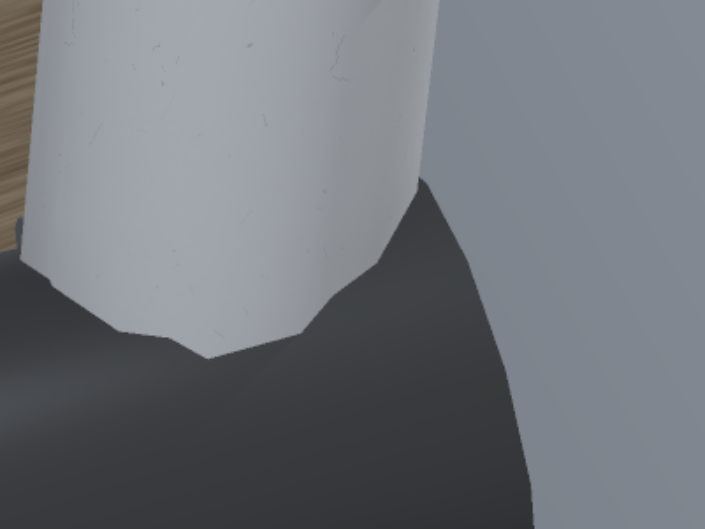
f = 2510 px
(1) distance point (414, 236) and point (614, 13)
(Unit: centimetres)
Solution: 31.6
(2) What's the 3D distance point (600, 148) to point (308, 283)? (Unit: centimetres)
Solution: 35.7
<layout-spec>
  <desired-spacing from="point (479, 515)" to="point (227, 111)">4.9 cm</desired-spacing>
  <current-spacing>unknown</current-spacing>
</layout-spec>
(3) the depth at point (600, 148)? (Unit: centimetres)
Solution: 62.5
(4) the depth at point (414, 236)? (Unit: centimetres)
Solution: 28.5
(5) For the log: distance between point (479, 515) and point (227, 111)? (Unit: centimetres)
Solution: 5.3
